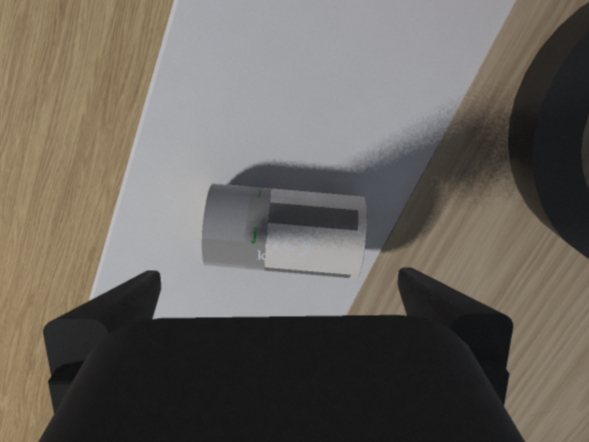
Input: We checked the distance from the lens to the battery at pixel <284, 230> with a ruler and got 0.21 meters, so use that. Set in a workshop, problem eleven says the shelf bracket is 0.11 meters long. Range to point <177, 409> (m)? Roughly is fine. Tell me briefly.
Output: The distance from the camera to point <177, 409> is 0.09 meters.
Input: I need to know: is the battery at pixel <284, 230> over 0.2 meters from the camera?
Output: yep
